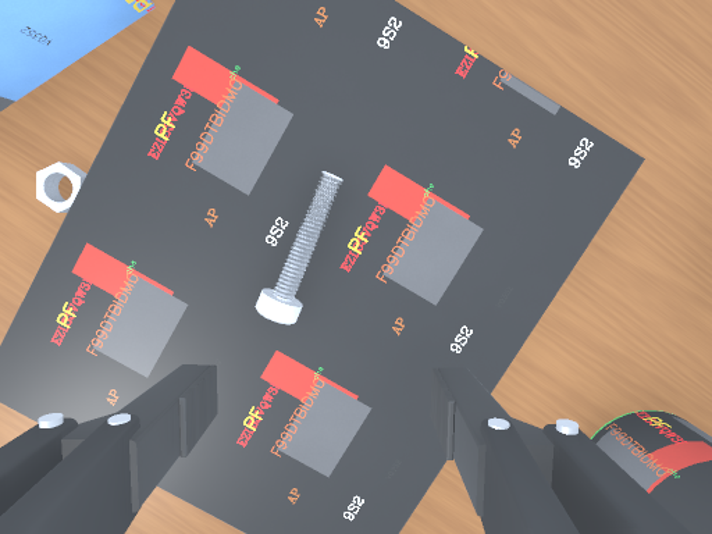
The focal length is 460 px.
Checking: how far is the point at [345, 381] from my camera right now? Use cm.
about 17 cm
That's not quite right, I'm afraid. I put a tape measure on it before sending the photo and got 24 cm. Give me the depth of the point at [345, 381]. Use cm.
24 cm
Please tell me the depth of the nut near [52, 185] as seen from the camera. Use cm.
about 29 cm
